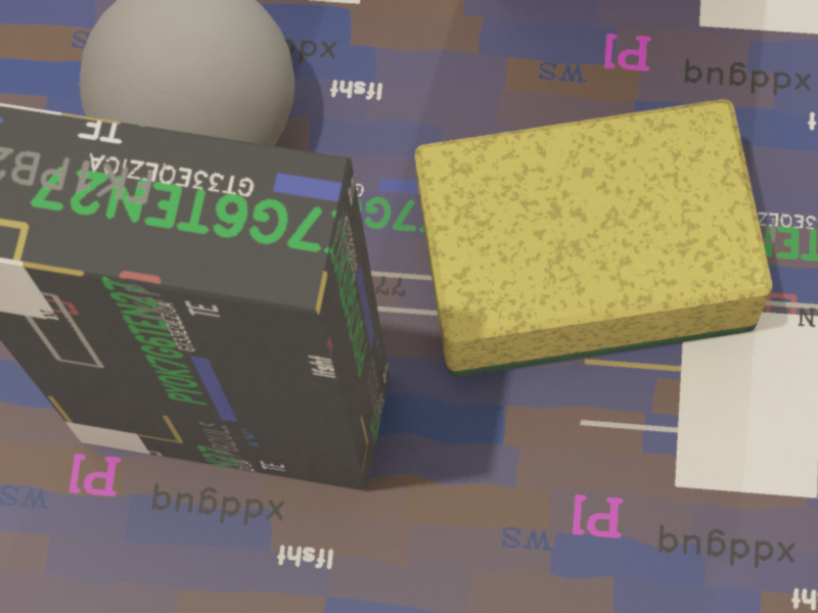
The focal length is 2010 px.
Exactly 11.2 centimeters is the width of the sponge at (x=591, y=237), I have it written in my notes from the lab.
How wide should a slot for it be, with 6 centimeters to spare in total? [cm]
17.2 centimeters.

